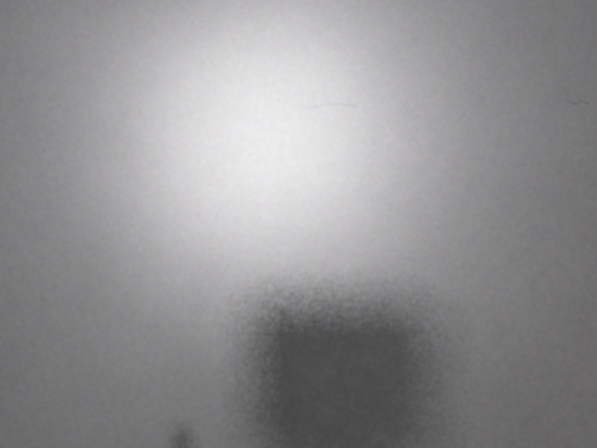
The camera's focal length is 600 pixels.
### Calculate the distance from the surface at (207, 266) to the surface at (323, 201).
Approximately 5.2 centimetres.

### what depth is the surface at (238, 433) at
Maybe 23.6 centimetres.

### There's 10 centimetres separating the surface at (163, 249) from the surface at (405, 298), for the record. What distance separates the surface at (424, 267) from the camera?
Depth: 24.4 centimetres.

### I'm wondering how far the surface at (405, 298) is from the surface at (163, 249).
The stated value is 10 centimetres.

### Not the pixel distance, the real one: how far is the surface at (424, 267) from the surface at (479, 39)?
I get 9.2 centimetres.

